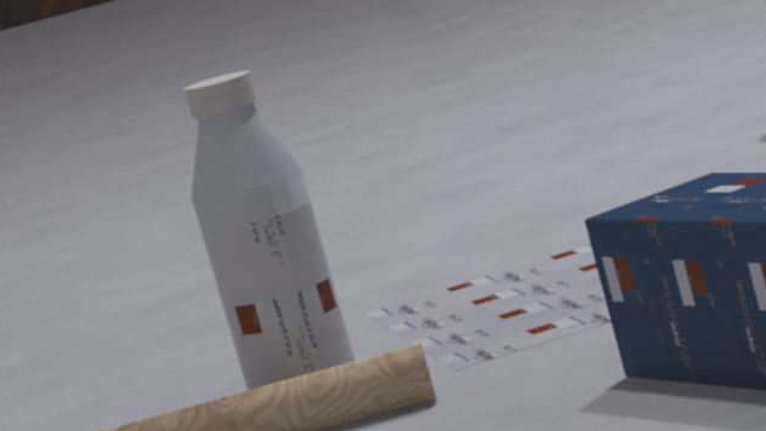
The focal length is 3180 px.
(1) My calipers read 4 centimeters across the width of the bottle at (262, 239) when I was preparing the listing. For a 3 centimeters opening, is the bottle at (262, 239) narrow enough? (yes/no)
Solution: no
